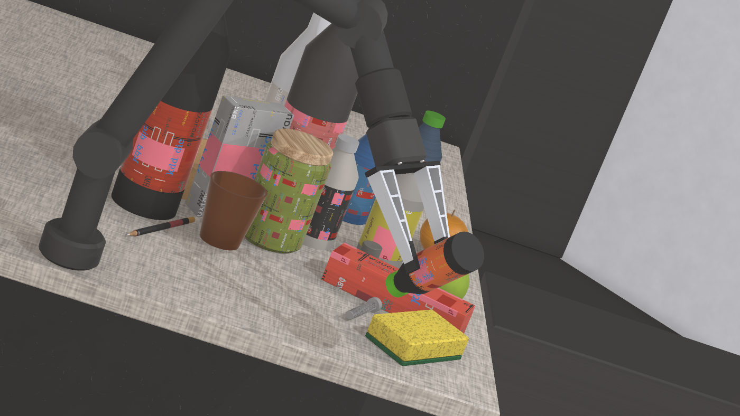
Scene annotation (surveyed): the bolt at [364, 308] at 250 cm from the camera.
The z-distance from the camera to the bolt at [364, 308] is 250 cm.
